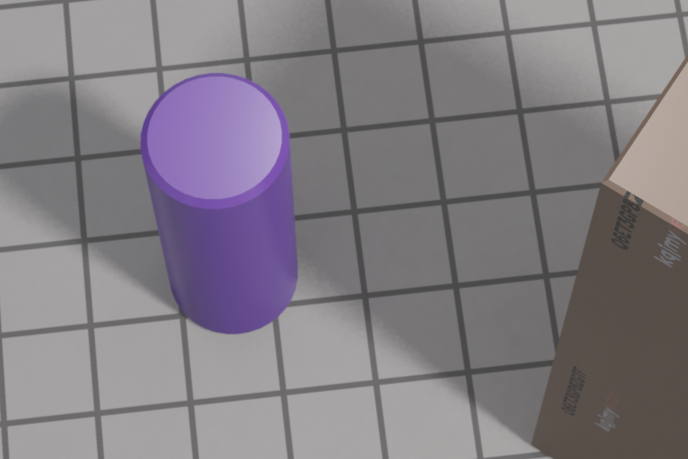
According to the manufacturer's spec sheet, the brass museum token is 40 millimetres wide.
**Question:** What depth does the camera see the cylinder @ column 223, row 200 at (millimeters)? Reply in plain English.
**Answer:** The camera is separated from the cylinder @ column 223, row 200 by 430 millimetres.

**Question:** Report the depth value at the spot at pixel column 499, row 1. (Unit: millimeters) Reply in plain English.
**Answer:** Along the camera's viewing axis, the spot at pixel column 499, row 1 is 533 millimetres out.

